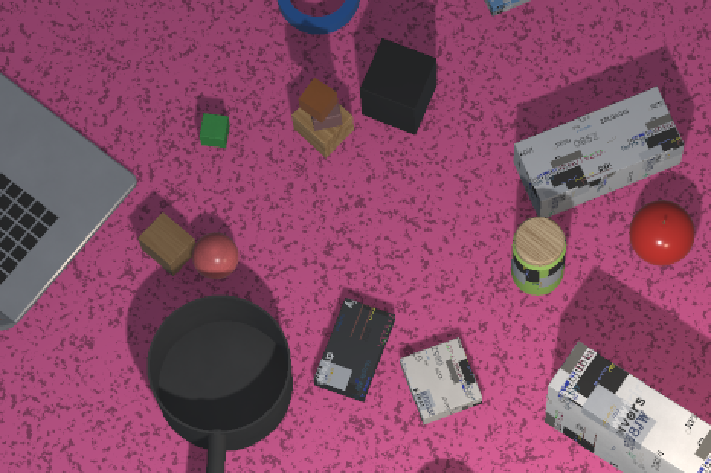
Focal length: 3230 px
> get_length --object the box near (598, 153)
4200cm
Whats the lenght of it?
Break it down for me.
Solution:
4200cm can't be right, so I'll go by the picture.
Depth ≈ 390.7 cm
Edges: (523, 183), (673, 123)
Size in the image = √((673 - 523)² + (183 - 123)²) = 162 px
Physical size = depth × size in the image / focal length = 390.7 × 162 / 3230 = 19.6 cm
